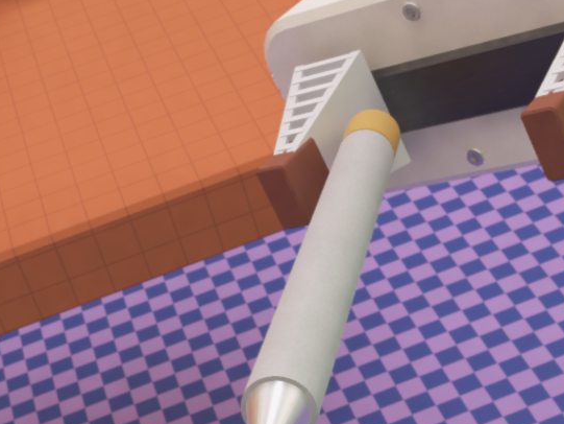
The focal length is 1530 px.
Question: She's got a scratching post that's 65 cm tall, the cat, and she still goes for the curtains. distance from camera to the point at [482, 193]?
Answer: 200.2 cm

